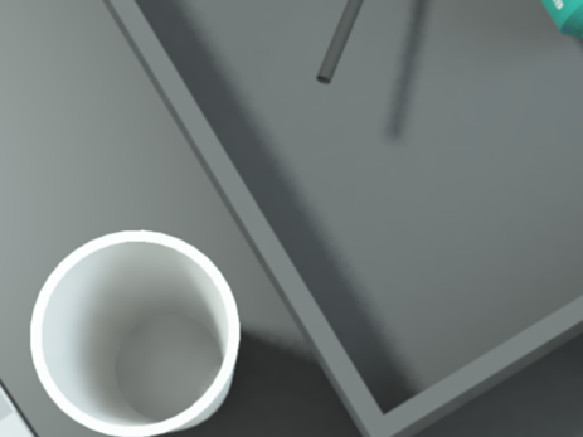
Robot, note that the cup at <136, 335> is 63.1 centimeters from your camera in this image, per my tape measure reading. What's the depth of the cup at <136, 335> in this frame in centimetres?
63.1

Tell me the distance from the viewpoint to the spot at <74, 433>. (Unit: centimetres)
63

